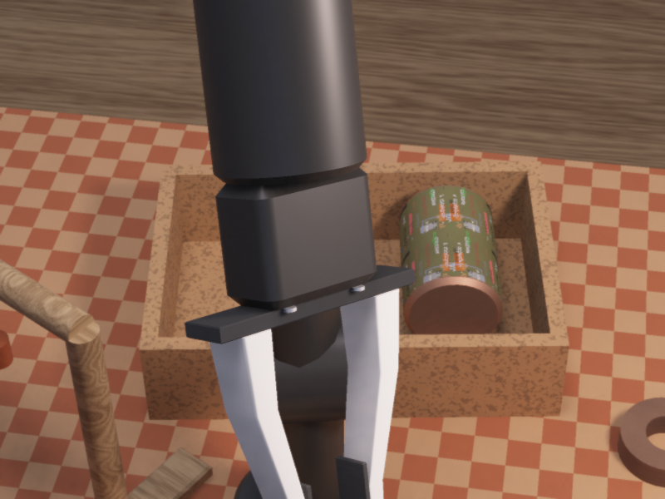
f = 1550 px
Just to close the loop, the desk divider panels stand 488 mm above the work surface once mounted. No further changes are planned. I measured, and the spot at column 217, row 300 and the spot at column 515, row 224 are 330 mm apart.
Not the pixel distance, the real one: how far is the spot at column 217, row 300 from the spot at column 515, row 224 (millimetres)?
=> 330
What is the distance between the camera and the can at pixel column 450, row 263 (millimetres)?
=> 1506
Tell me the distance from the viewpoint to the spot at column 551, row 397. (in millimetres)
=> 1477
